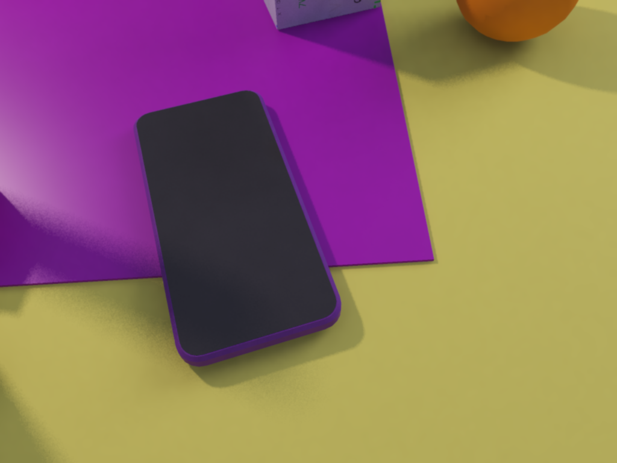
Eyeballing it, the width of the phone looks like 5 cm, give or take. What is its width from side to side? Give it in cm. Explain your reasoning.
Distance from the camera ≈ 25.0 cm
Edges: (156, 245), (302, 200)
Size in the image = √((302 − 156)² + (245 − 200)²) = 153 px
Focal length ≈ 560 px
Actual size = distance from the camera × size in the image / focal length = 25.0 × 153 / 560 = 6.8 cm
